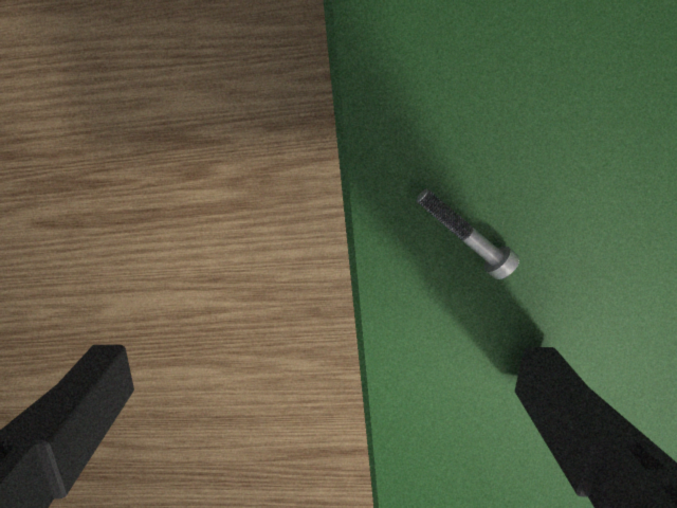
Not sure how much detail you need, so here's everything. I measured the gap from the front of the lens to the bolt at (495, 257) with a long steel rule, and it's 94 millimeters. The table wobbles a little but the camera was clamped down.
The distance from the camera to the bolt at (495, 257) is 94 millimeters.
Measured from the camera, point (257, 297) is 838 millimeters away.
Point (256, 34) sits 641 millimeters from the camera.
